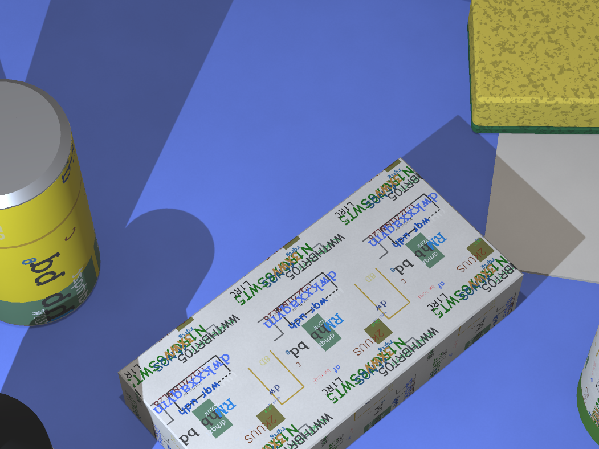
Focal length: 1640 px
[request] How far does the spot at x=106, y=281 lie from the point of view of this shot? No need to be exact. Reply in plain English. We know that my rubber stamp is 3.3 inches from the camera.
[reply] Roughly 32 inches from the viewpoint.
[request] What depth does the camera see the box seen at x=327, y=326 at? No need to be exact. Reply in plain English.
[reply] Roughly 29 inches.
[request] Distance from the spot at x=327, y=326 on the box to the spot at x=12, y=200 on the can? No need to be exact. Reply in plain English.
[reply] My estimate is 6 inches.
